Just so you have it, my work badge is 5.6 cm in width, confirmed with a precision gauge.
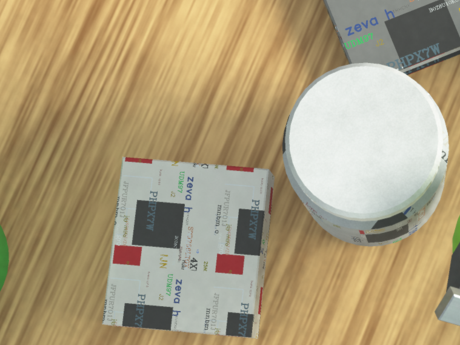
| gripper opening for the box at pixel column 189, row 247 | 7.6 cm |
